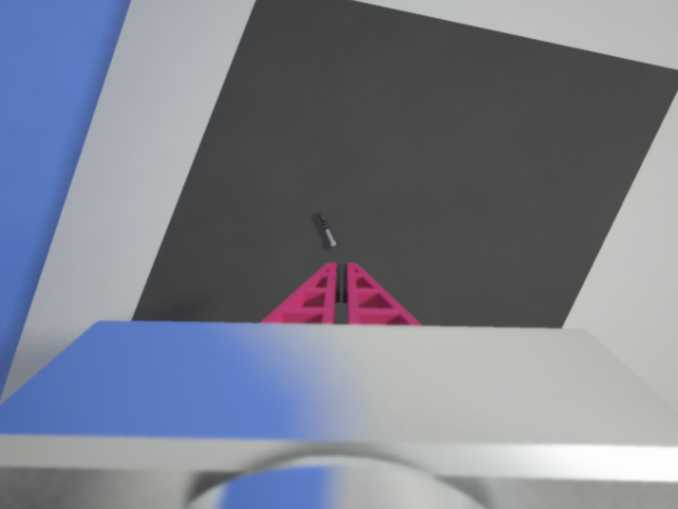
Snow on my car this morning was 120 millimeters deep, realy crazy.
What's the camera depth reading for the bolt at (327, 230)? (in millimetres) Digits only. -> 241
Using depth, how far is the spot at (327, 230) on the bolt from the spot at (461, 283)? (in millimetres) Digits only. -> 106
